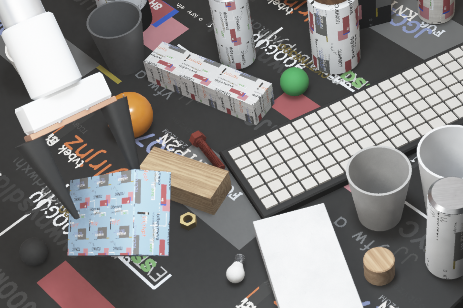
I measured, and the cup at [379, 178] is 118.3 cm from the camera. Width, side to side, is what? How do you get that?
Depth = 118.3 cm (from the question)
Edge pixels: (348, 180), (406, 194)
Size in the image = √((406 − 348)² + (194 − 180)²) = 60 px
Focal length ≈ 1020 px
Actual size = depth × size in the image ÷ focal length = 118.3 × 60 ÷ 1020 = 7.0 cm
